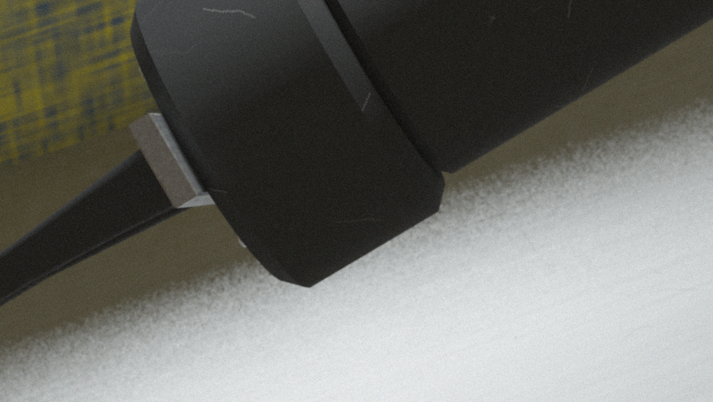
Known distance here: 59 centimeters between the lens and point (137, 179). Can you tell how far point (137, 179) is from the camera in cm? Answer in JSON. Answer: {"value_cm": 59}
